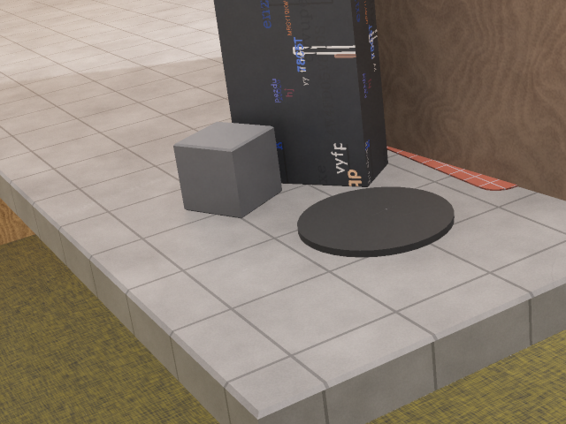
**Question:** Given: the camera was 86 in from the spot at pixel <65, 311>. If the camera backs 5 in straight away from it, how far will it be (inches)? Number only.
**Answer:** 91

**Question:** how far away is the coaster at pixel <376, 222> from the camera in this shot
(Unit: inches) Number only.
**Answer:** 23.9

